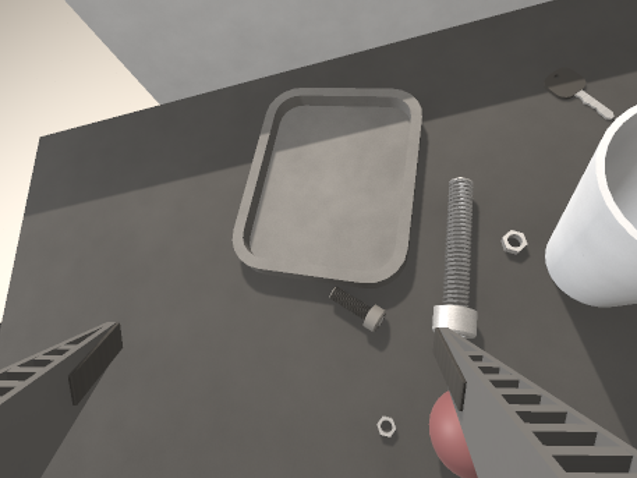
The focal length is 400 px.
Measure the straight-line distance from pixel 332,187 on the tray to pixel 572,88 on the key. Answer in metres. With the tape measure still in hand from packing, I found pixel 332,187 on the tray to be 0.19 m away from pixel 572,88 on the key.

0.19 m.

